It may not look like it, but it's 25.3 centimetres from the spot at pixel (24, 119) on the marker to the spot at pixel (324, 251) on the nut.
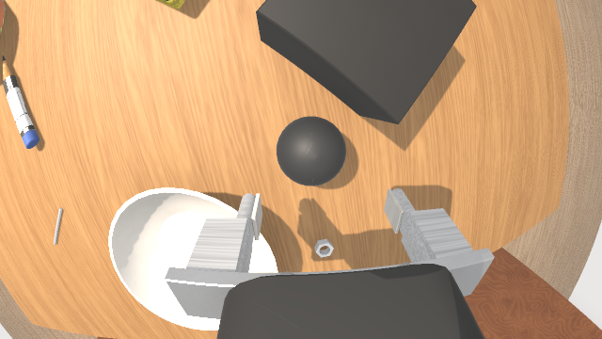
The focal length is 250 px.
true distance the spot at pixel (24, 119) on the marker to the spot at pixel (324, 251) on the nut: 25.3 centimetres
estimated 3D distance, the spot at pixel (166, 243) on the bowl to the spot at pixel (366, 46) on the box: 16.6 centimetres
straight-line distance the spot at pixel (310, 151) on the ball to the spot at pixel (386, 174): 7.1 centimetres
